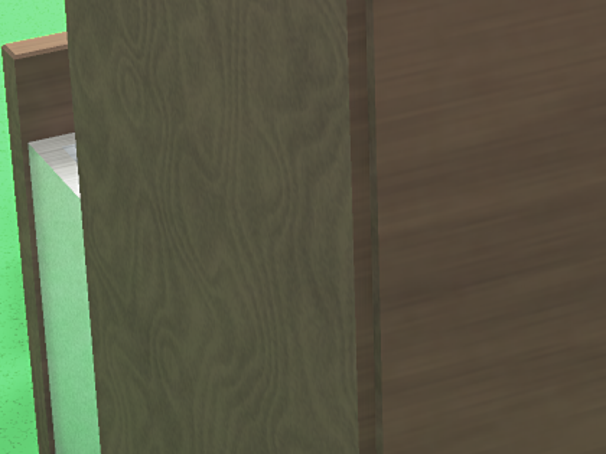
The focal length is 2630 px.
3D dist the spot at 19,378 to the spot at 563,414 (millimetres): 388
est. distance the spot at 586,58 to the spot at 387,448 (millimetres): 95
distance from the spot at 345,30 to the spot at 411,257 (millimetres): 54
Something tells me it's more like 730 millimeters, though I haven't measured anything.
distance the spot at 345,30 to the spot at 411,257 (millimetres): 54
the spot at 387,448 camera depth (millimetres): 571
